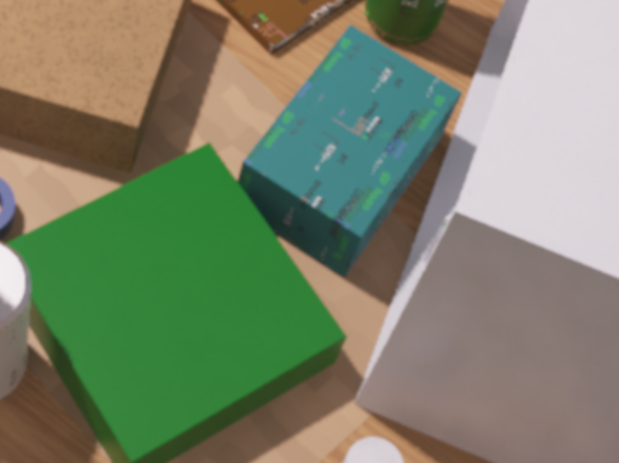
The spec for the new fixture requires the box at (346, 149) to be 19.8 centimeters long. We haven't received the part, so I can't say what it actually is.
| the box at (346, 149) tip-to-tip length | 16.4 centimeters. |
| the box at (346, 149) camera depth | 109.8 centimeters. |
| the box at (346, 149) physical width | 10.4 centimeters. |
